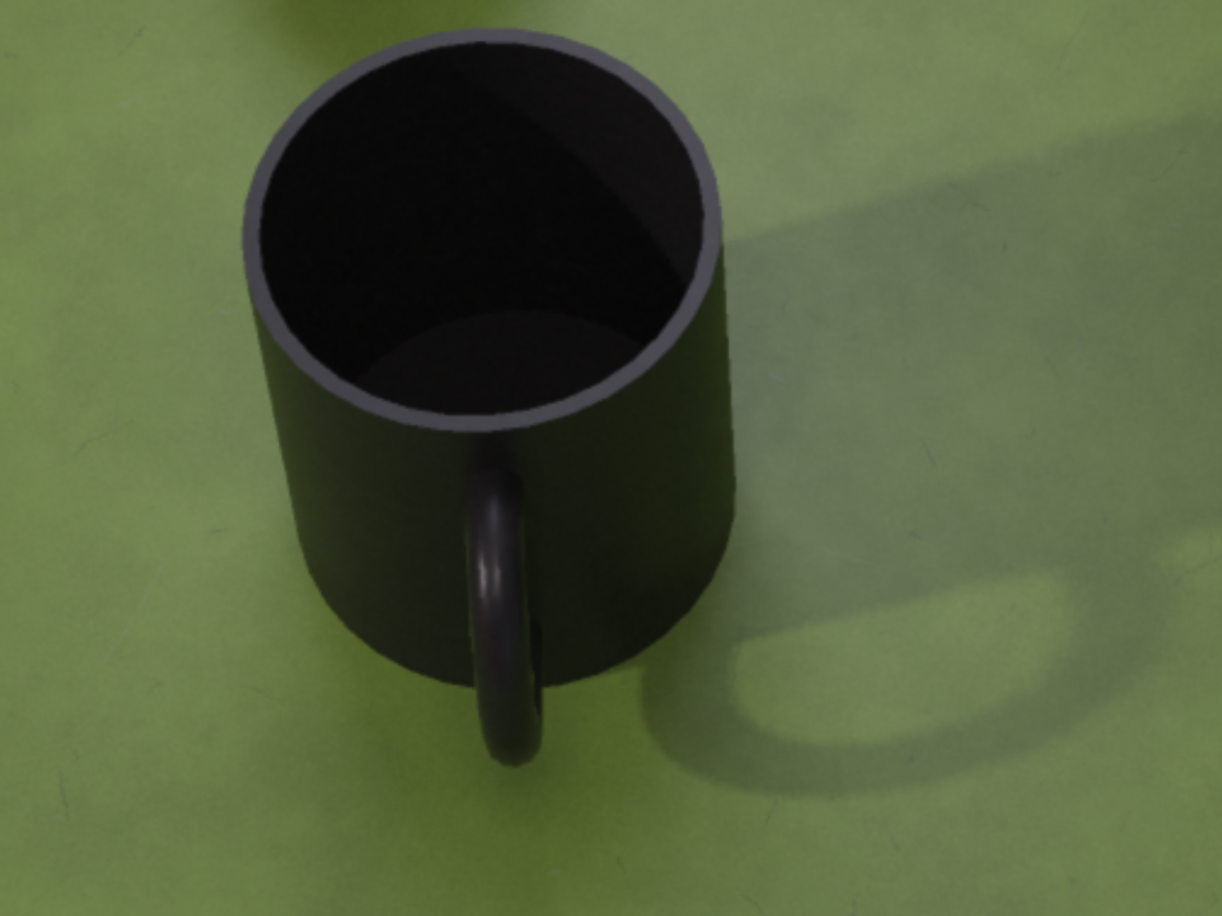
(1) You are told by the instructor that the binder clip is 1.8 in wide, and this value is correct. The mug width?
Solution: Around 3.2 in, I'd say.
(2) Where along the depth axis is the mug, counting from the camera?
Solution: About 38.4 in from the camera.
